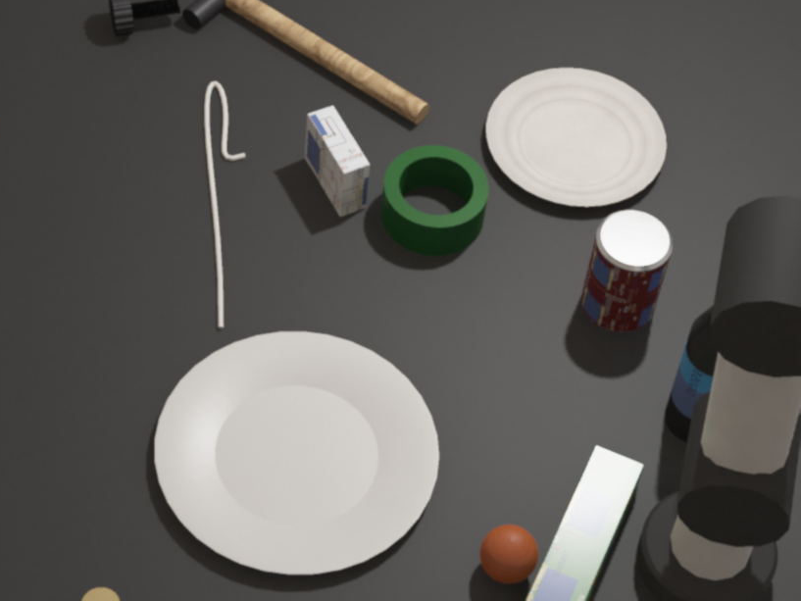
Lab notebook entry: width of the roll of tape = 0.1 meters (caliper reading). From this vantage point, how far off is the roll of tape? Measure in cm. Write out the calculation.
Real span ~ 10.0 cm, as given
Opposite edges: (383, 192), (484, 209)
Apparent span = sqrt((484 - 383)**2 + (209 - 192)**2) = 102 px
Focal length ~ 2150 px
Distance = focal length * real span / apparent span = 2150 * 10.0 / 102 = 210.8 cm
